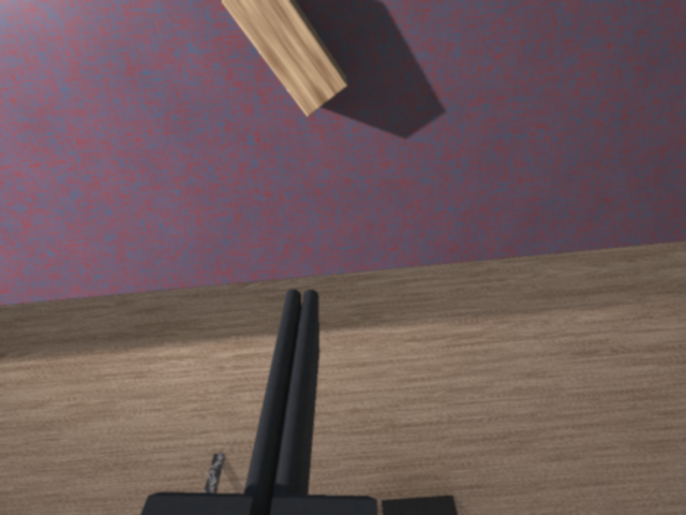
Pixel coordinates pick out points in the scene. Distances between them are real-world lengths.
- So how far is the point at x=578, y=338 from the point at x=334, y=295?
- 103.4 centimetres
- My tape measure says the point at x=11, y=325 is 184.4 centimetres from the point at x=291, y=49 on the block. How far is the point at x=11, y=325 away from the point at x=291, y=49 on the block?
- 184.4 centimetres
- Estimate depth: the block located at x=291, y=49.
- 32.2 centimetres
